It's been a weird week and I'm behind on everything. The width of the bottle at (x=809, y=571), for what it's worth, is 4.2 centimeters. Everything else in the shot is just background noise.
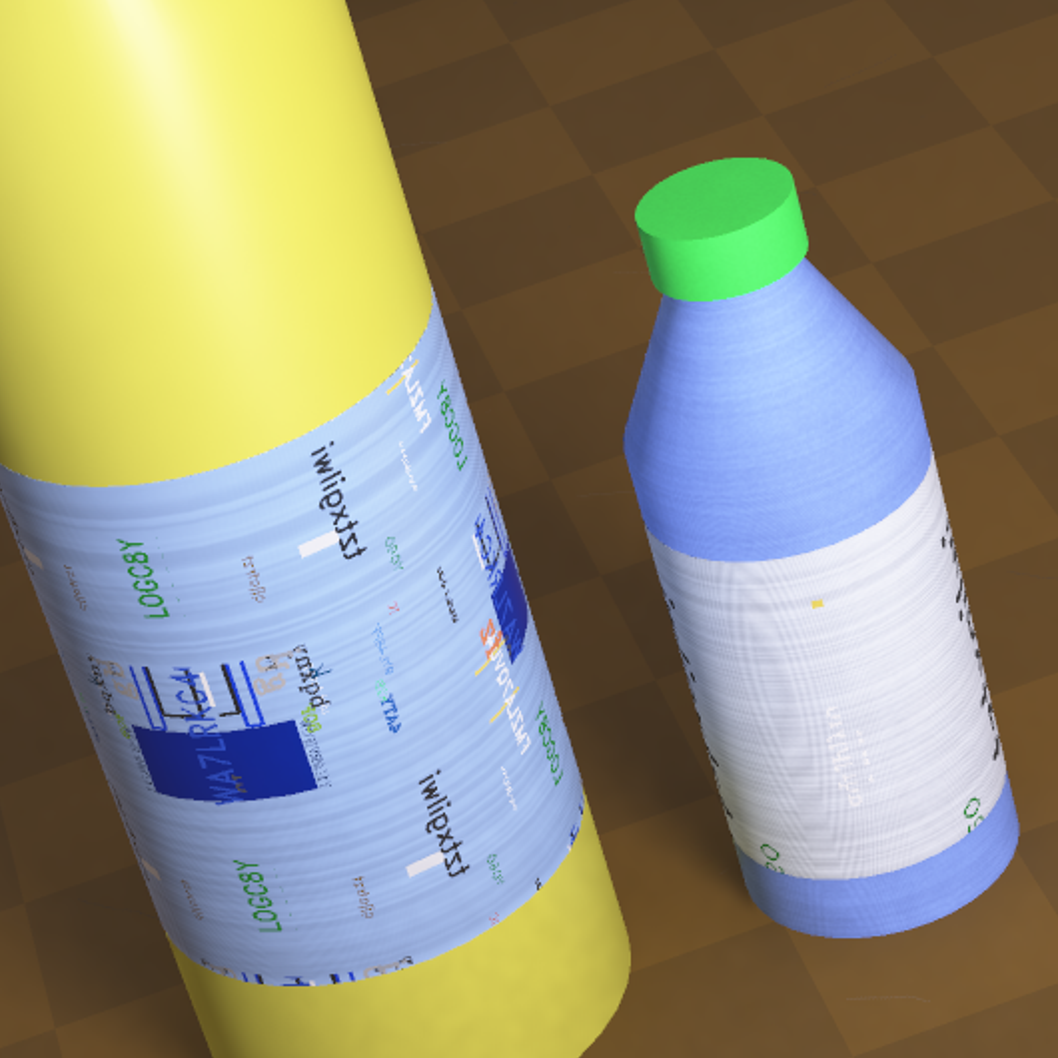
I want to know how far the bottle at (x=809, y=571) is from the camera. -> The depth is 60 centimeters.
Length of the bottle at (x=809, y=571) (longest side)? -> It's 12.1 centimeters long.
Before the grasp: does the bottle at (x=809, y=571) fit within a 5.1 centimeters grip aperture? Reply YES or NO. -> YES
